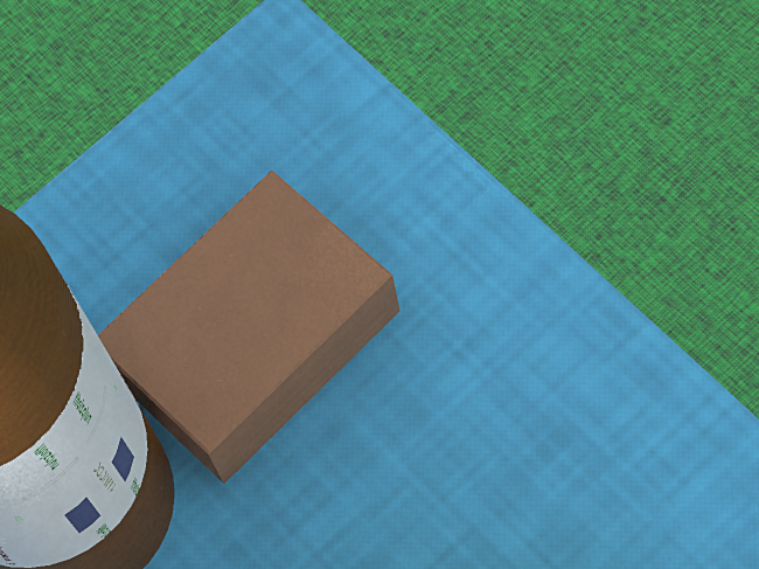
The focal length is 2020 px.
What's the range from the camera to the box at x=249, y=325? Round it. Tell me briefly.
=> About 55 centimeters.
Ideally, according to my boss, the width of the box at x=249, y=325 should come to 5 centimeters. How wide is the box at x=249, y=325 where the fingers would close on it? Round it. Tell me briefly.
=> My estimate is 7 centimeters.
